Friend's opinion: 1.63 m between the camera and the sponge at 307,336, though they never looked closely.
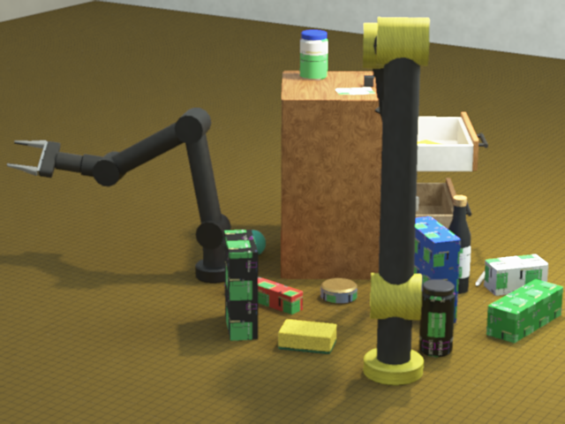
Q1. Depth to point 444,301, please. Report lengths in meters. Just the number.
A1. 2.89

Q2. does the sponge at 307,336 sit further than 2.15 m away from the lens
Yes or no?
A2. yes

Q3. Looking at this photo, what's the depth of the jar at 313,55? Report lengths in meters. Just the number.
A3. 3.38

